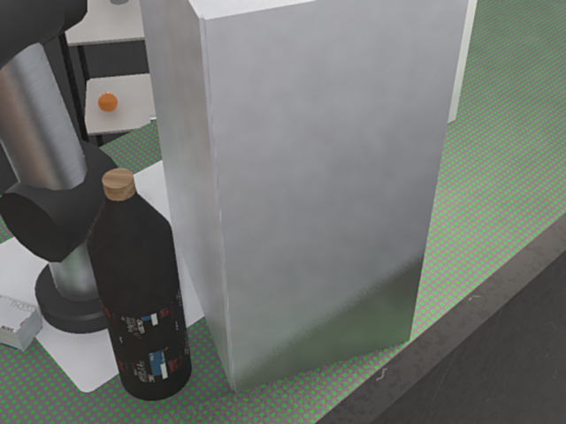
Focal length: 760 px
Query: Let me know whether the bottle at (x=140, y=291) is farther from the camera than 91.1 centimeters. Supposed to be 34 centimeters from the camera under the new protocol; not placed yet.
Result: no
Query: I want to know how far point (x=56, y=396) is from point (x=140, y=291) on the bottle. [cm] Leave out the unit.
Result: 23.4
